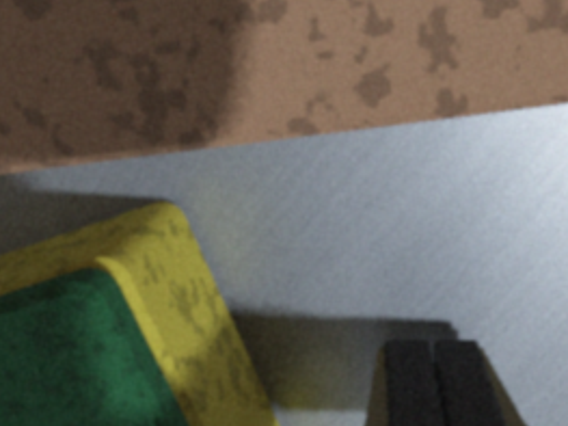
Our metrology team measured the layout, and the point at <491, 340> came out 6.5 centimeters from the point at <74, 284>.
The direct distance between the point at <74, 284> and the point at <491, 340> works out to 6.5 centimeters.
